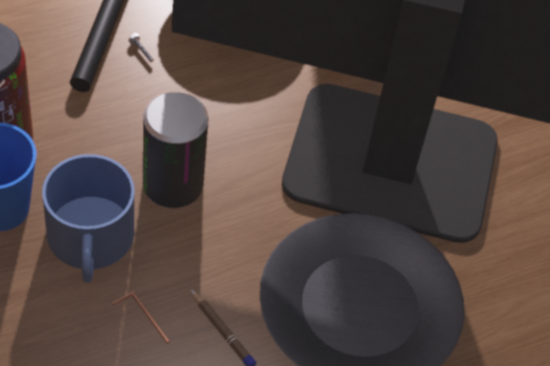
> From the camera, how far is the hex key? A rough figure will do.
1.3 m
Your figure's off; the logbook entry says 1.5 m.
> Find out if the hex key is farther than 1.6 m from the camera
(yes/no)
no
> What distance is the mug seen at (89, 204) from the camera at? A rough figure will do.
1.6 m
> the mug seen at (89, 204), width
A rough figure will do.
0.1 m
